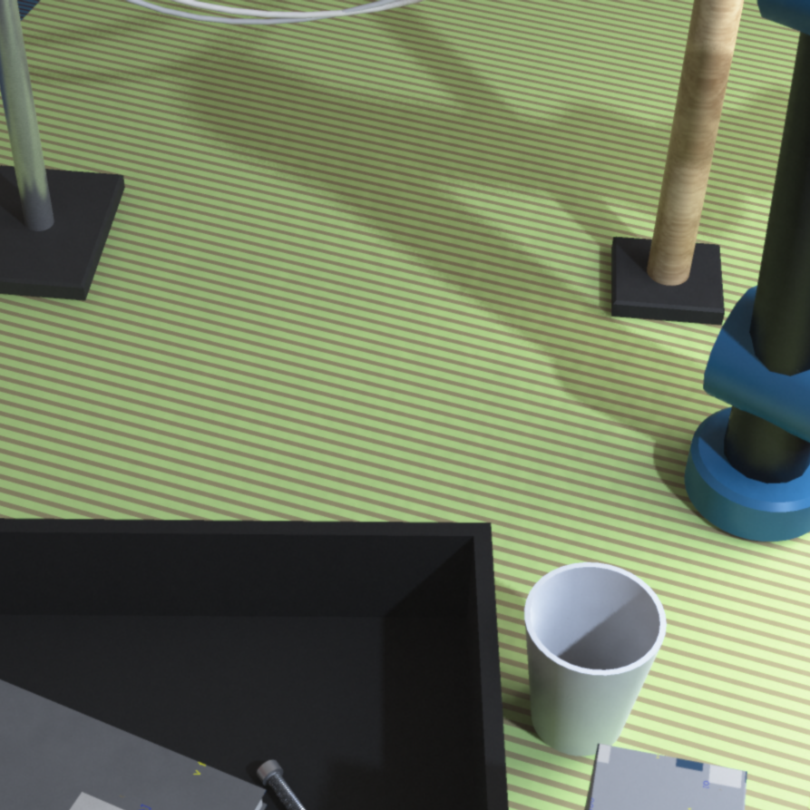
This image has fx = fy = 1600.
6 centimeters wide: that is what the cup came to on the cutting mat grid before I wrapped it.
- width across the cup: 6 centimeters.
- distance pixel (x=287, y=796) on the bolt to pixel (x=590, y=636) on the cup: 17 centimeters.
